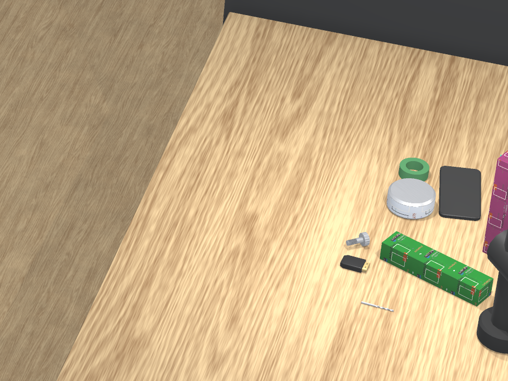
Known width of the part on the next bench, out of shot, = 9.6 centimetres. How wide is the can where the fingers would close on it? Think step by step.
Depth: about 484.3 cm
Edges: (387, 195), (434, 202)
Size in the image = sqrt((434 - 387)^2 + (202 - 195)^2) = 48 px
Focal length: about 2740 px
True size = depth * size in the image / focal length = 484.3 * 48 / 2740 = 8.5 cm
